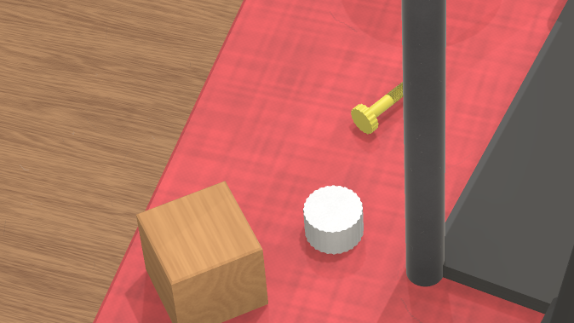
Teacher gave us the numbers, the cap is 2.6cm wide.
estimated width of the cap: 2.6cm
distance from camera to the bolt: 91.5cm
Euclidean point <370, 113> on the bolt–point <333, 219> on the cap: 6.5cm
